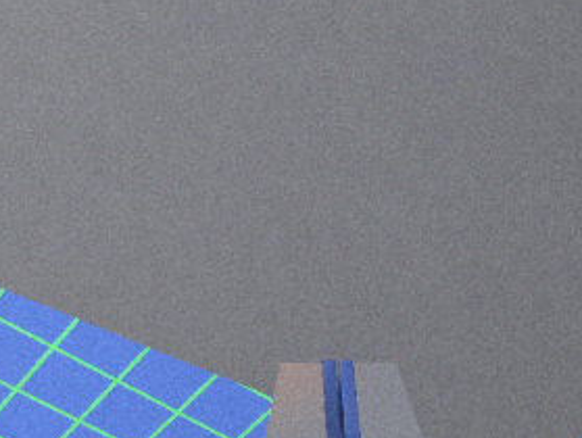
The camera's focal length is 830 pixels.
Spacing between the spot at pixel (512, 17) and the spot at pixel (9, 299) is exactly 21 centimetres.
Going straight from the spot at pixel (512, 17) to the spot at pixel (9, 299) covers 21 centimetres.
